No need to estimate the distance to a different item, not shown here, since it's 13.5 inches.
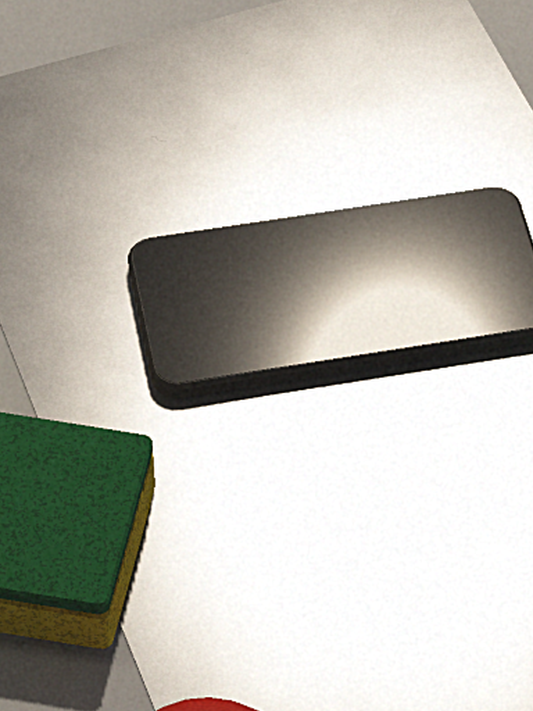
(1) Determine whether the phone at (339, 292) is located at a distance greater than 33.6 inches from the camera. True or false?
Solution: true
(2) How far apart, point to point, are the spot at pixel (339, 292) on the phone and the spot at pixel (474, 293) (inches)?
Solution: Estimated: 2 inches.
